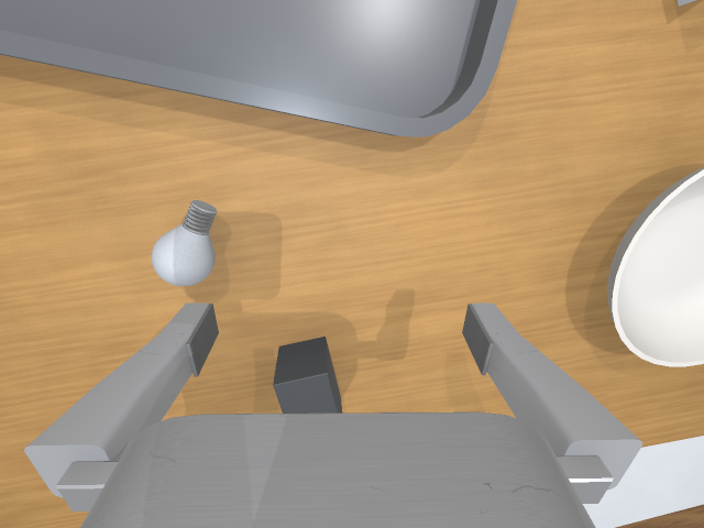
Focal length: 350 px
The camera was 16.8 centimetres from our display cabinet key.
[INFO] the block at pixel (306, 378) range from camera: 17.6 centimetres.
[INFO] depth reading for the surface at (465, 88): 14.9 centimetres.
